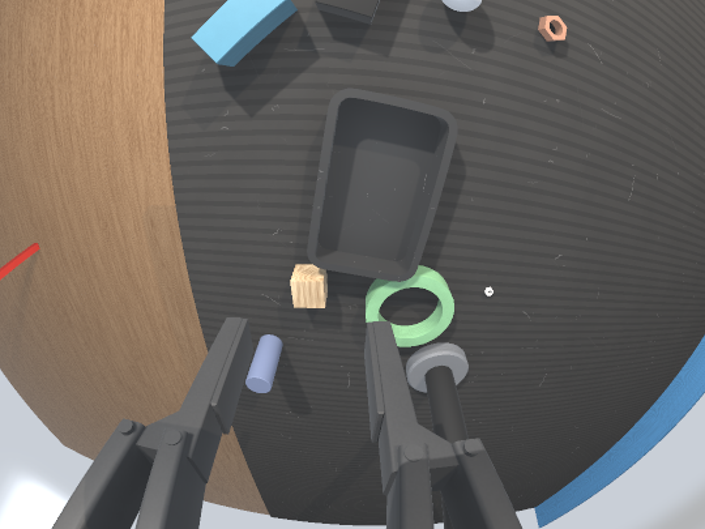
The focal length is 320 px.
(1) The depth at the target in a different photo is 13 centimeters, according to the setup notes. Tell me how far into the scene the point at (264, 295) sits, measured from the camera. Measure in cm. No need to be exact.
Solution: 38 centimeters
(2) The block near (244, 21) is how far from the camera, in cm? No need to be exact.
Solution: 19 centimeters
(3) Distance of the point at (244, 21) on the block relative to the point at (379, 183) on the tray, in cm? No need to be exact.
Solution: 20 centimeters
